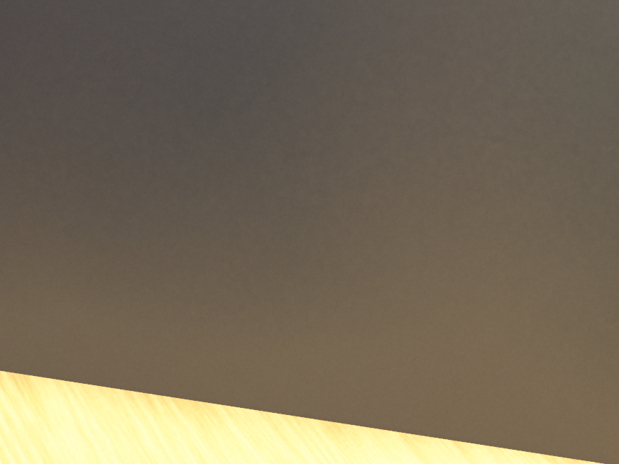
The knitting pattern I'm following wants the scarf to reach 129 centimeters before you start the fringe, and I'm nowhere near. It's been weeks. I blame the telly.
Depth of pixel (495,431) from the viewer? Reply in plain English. Seen from the camera, pixel (495,431) lies at a depth of 33 centimeters.
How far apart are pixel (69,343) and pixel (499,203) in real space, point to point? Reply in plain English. The direct distance between pixel (69,343) and pixel (499,203) works out to 16 centimeters.
